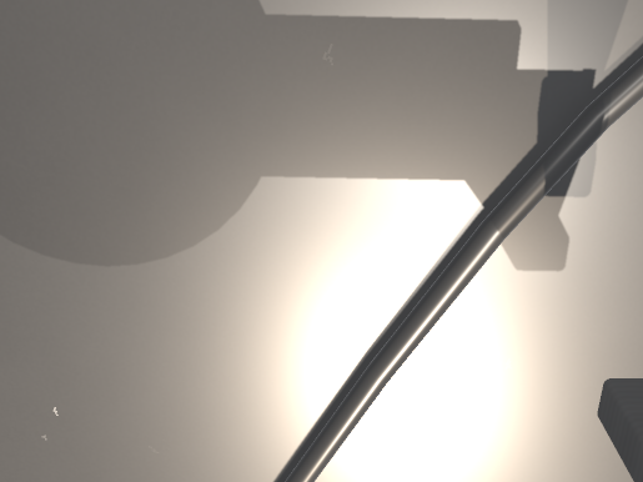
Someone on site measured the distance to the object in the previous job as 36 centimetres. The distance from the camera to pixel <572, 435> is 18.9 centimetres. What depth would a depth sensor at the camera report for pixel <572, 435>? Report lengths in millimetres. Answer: No need to estimate: it's 189 millimeters.
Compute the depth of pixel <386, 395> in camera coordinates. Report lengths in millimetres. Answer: The camera is 185 millimeters from pixel <386, 395>.
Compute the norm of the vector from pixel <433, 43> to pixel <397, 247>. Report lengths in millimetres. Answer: I get 45 millimeters.
